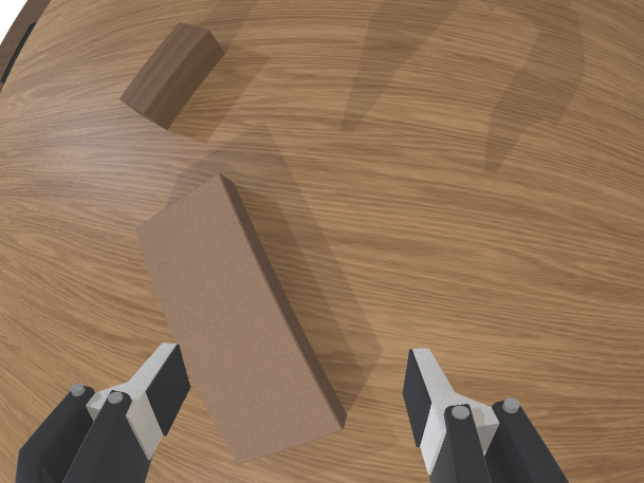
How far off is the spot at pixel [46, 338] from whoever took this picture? about 0.205 metres
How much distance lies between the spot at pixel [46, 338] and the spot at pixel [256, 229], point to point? about 0.218 metres
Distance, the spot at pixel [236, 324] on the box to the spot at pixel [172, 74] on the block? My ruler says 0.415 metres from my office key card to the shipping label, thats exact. about 0.16 metres
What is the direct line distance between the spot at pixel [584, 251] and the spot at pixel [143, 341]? about 0.277 metres
